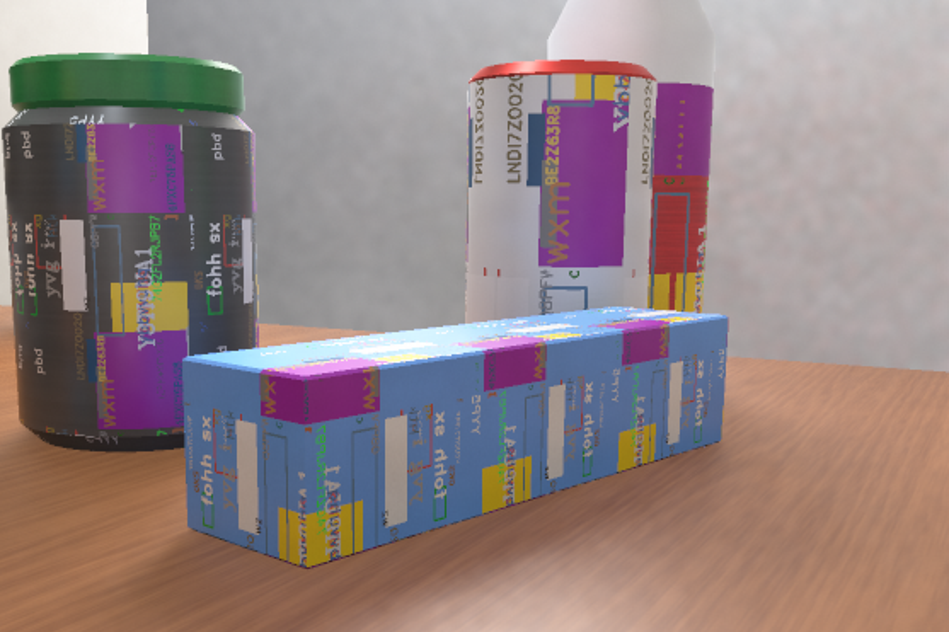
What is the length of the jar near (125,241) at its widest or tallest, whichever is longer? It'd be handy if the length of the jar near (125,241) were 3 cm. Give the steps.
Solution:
Distance ≈ 32.7 cm
Endpoints: (126, 54), (134, 450)
Size in pixels = √((134 − 126)² + (450 − 54)²) = 396 px
Focal length ≈ 1110 px
Actual size = distance × size in pixels / focal length = 32.7 × 396 / 1110 = 11.7 cm
